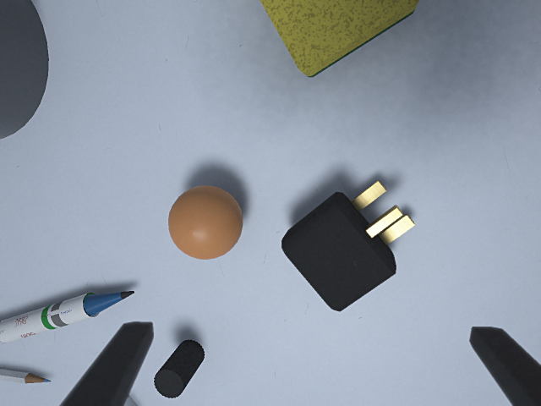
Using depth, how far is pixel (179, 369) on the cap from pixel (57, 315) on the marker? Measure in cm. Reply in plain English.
Straight-line distance, pixel (179, 369) on the cap to pixel (57, 315) on the marker: 8.8 centimeters.
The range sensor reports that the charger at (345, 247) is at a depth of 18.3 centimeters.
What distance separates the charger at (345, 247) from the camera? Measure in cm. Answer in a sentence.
Along the camera's viewing axis, the charger at (345, 247) is 18.3 centimeters out.
